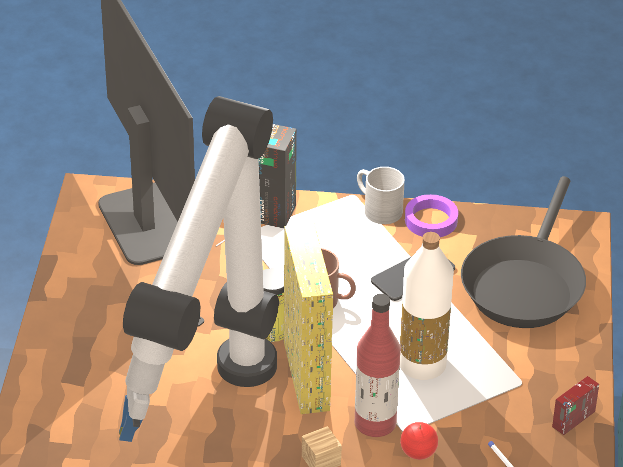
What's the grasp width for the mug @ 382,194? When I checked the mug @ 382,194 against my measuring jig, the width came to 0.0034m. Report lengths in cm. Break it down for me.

0.0034m can't be right, so I'll go by the picture.
Depth: about 406.3 cm
Edge pixels: (365, 195), (403, 195)
Size in the image = 403 - 365 = 38 px
Focal length: about 2050 px
True size = depth * size in the image / focal length = 406.3 * 38 / 2050 = 7.5 cm
